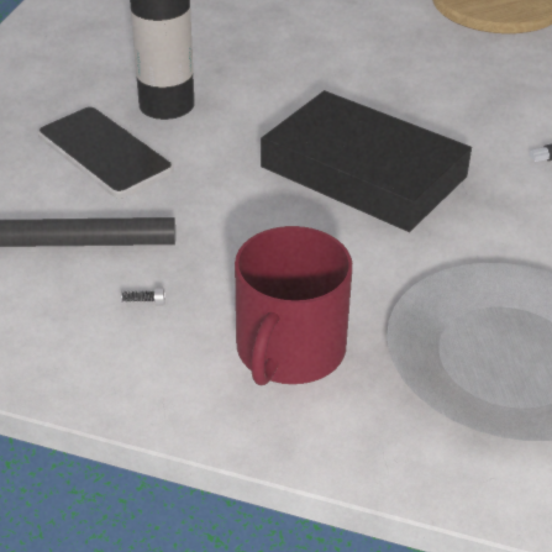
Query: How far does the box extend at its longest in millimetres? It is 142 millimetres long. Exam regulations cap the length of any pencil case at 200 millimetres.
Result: 142 millimetres
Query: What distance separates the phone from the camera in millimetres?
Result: about 839 millimetres
